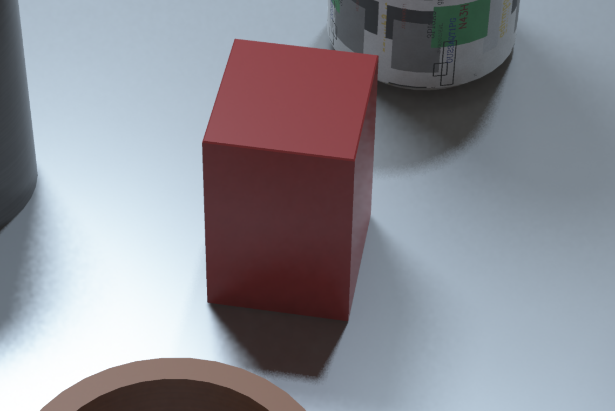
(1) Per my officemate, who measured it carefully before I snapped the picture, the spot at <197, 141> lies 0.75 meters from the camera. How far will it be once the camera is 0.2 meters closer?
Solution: 0.55 meters.
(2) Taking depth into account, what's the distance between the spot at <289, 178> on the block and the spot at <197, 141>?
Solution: 0.118 meters.
